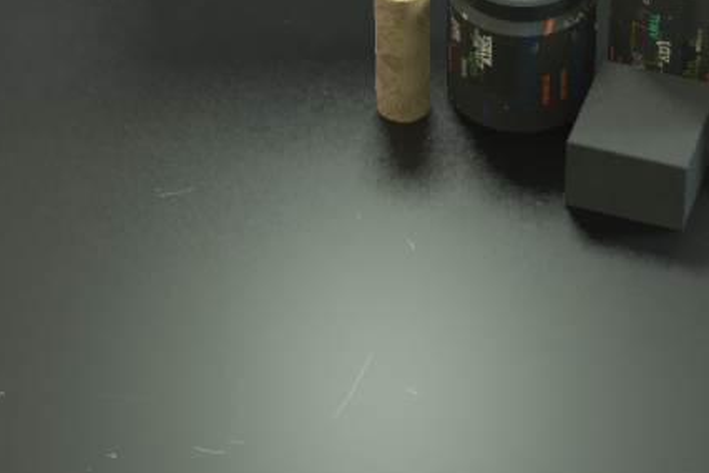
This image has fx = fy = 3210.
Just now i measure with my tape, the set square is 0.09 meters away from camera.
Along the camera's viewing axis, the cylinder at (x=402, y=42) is 1.71 meters out.
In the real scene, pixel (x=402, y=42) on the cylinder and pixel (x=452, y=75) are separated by 0.05 meters, point to point.
